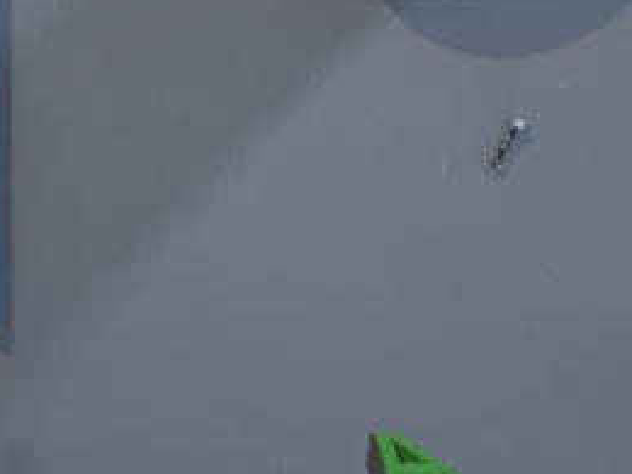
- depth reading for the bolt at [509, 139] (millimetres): 357
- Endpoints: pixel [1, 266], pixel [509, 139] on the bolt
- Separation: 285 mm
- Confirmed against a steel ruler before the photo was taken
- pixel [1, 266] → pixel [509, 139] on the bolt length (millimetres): 285
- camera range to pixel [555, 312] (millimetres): 422
